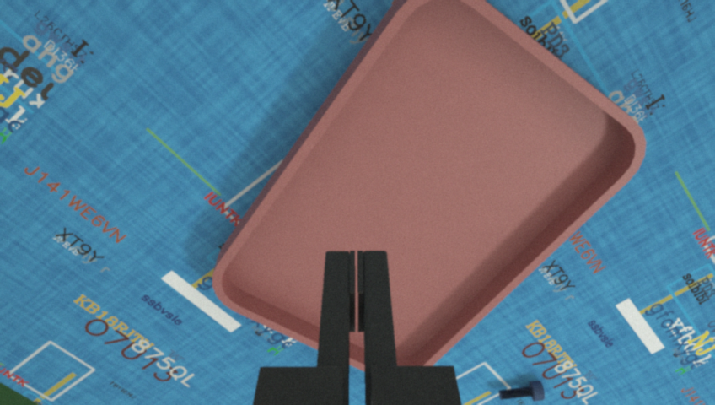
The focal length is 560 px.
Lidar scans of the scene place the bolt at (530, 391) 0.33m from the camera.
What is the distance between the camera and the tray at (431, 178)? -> 0.257m
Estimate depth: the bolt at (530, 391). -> 0.33m
